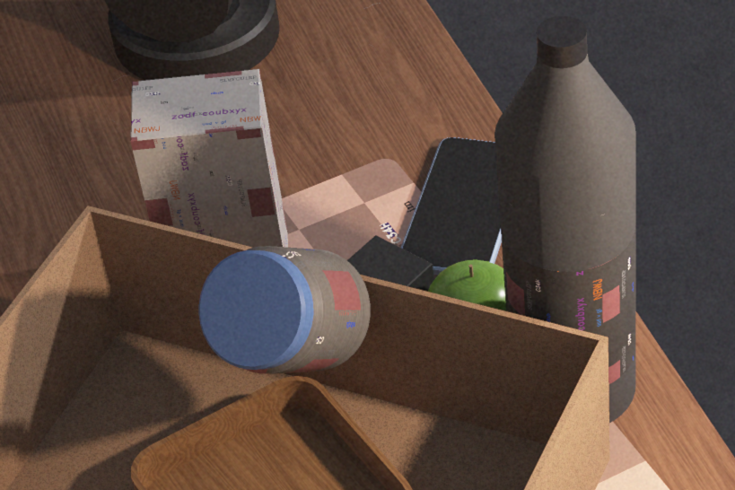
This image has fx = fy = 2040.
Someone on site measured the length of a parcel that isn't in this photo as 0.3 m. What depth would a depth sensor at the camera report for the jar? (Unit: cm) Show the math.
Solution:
Real size: about 11.4 cm
Edges: (199, 310), (370, 310)
Size in the image = 370 - 199 = 171 px
Depth = focal length * real size / size in the image = 2040 * 11.4 / 171 = 136.0 cm
